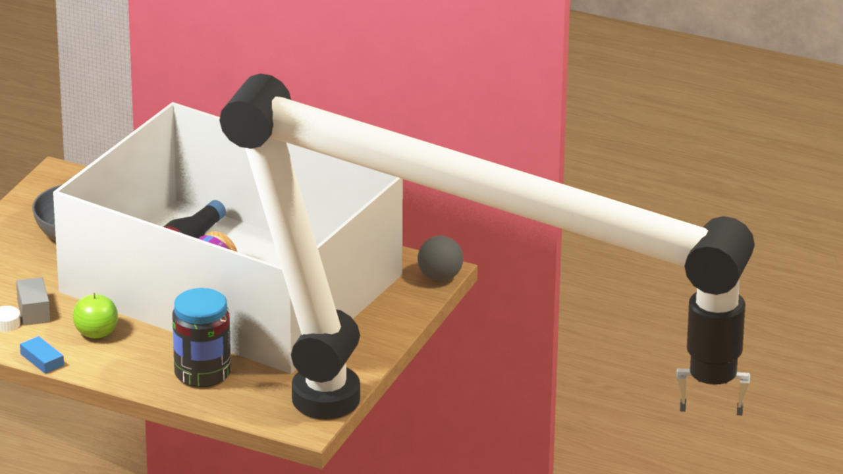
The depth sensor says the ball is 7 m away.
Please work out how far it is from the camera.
7 m

